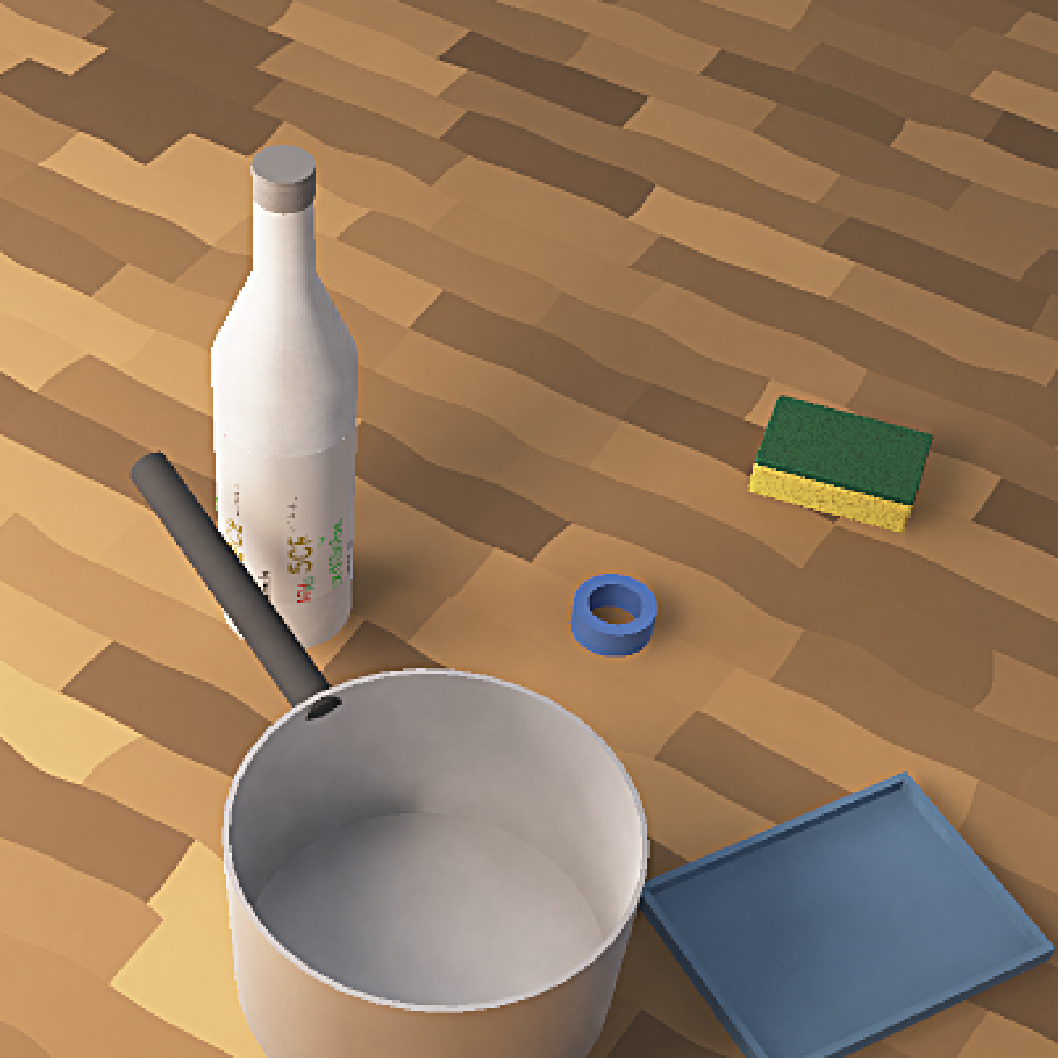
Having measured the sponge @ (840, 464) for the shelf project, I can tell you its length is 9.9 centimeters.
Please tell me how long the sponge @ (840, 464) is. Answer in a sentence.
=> It's 9.9 centimeters long.
